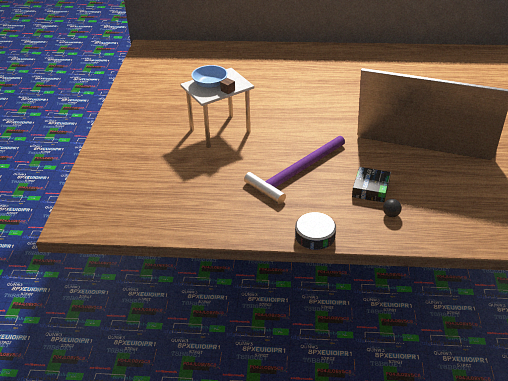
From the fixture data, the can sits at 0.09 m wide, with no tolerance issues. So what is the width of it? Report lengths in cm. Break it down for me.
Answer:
Actual span = 9.0 cm (as stated)
Answer: 9.0 cm
